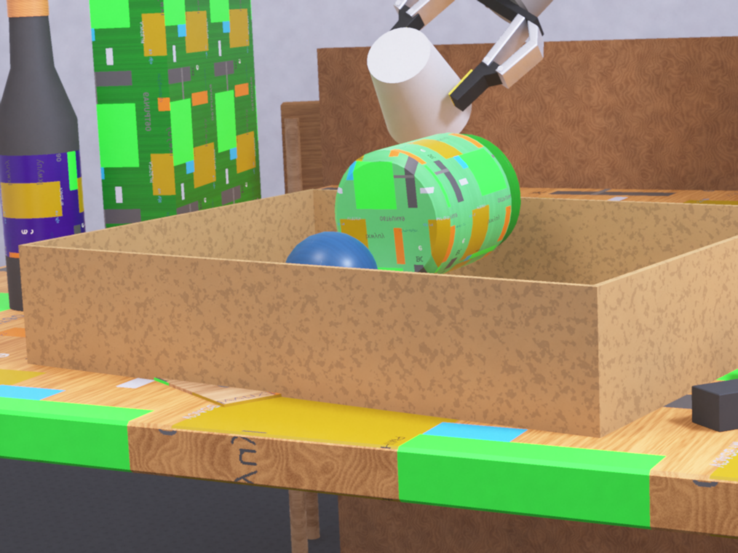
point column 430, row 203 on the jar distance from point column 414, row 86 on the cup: 26.6 centimetres
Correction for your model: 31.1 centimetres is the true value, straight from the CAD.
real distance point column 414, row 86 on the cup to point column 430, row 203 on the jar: 31.1 centimetres
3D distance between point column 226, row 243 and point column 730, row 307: 46.5 centimetres
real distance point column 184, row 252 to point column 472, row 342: 41.6 centimetres
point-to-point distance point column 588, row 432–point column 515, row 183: 35.9 centimetres
